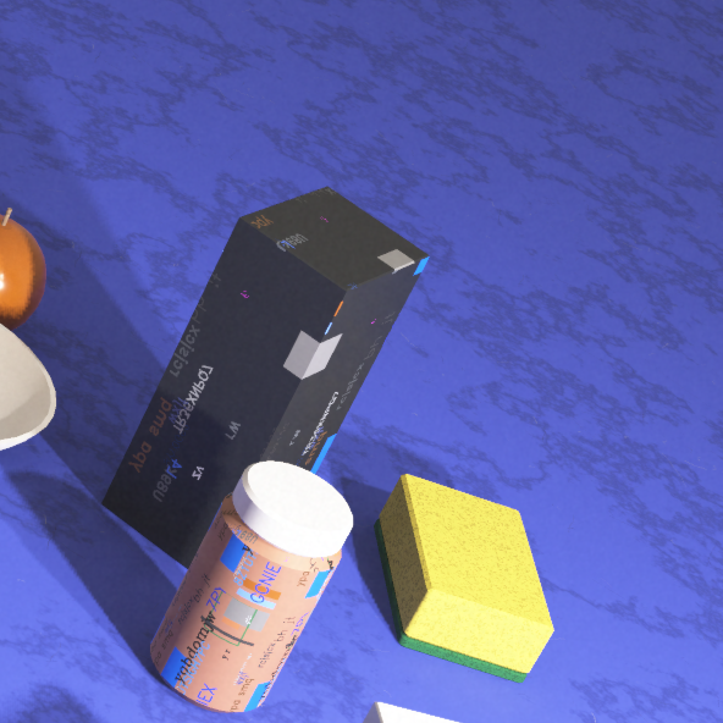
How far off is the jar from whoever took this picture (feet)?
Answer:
4.1 ft
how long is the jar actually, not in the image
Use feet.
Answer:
0.4 ft
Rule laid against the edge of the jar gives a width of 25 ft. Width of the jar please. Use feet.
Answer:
25 ft can't be right. It looks like about 0.2 ft.
